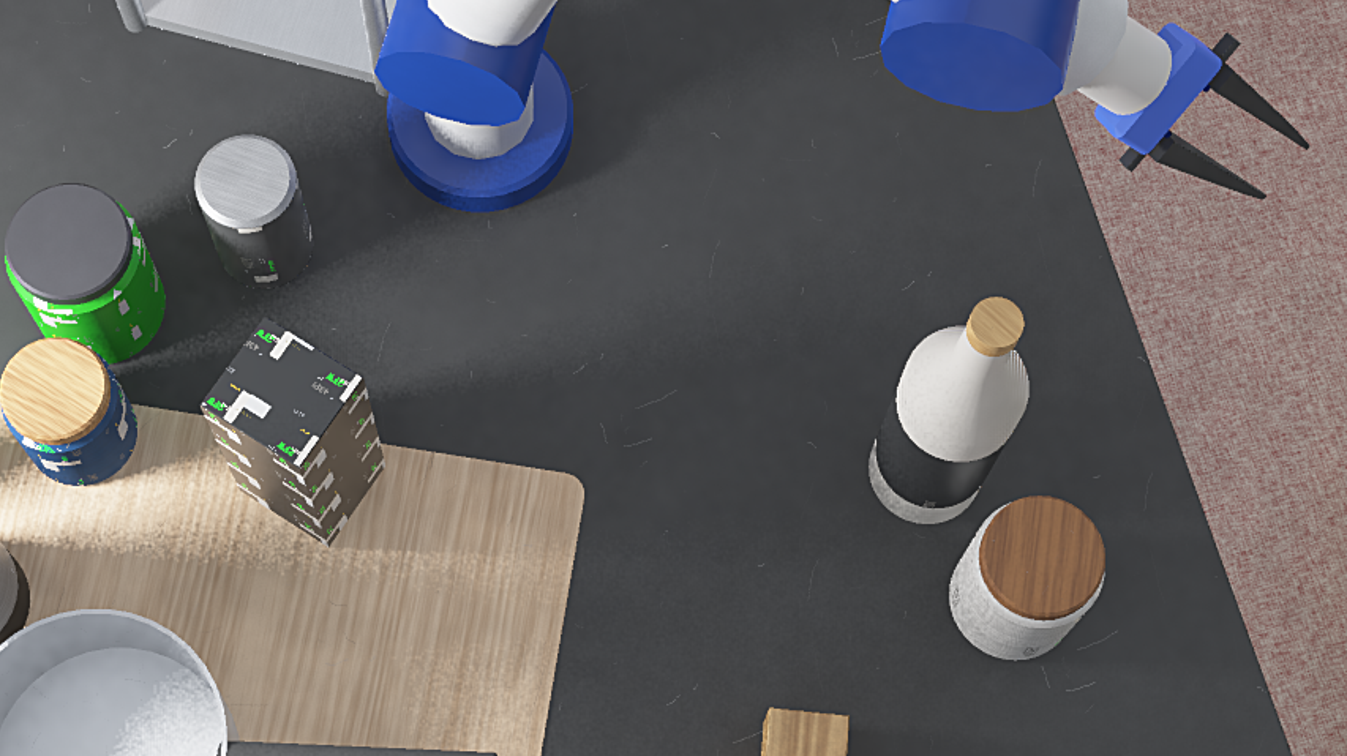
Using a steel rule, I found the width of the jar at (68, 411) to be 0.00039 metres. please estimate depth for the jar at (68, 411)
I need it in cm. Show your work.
0.00039 metres can't be right, so I'll go by the picture.
Physical size ≈ 7.2 cm
Edges: (20, 443), (116, 379)
Apparent size = √((116 - 20)² + (443 - 379)²) = 115 px
Focal length ≈ 2490 px
Depth = focal length · physical size / apparent size = 2490 · 7.2 / 115 = 155.9 cm
